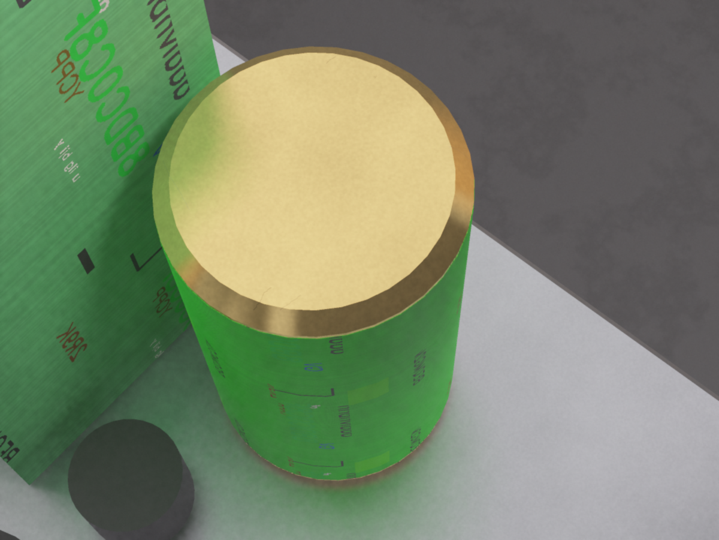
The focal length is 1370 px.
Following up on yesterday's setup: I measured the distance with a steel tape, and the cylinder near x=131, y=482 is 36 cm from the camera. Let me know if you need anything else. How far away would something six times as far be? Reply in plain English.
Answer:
Going by the figure you gave, it's 216 cm.
